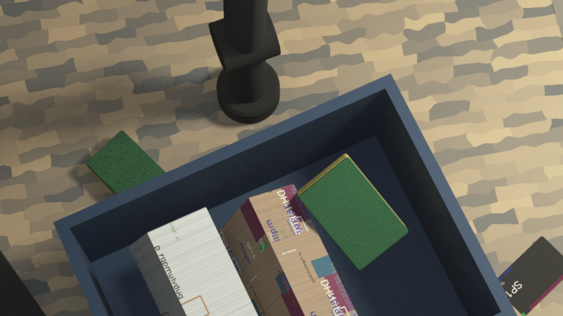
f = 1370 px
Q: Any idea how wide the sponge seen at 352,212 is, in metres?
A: roughly 0.07 m
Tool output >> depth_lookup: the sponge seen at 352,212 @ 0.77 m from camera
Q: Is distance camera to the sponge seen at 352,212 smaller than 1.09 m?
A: yes
